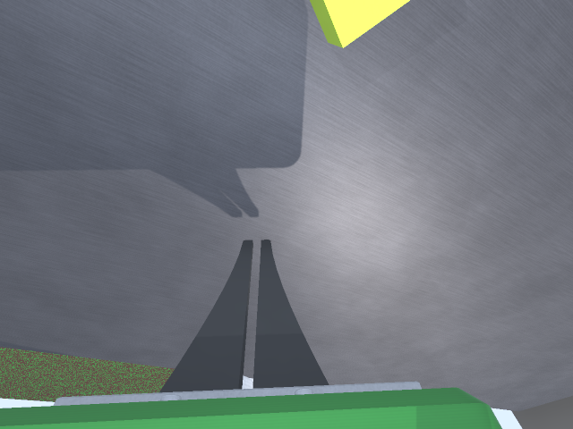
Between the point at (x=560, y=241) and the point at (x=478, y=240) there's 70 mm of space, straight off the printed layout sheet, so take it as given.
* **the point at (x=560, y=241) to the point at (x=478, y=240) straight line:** 70 mm
